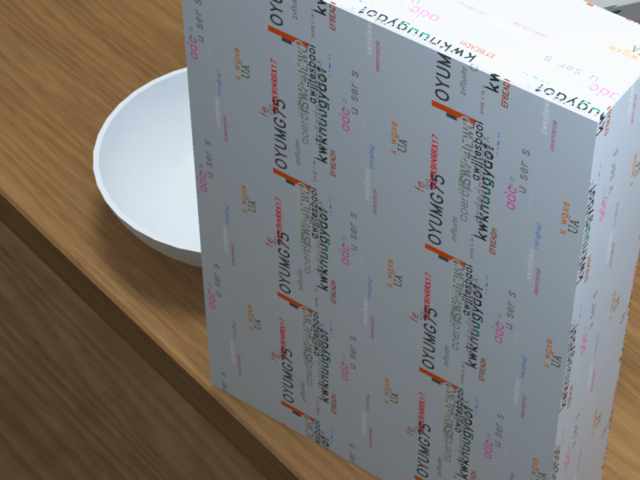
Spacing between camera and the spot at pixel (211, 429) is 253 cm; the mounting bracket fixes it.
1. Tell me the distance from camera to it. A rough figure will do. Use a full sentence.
The camera is separated from the spot at pixel (211, 429) by 253 cm.
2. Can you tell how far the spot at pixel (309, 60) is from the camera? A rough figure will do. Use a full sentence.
In camera coordinates, the spot at pixel (309, 60) has a depth of 91 cm.
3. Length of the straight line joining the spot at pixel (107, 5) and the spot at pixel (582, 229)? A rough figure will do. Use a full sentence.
The spot at pixel (107, 5) and the spot at pixel (582, 229) are 65 cm apart.
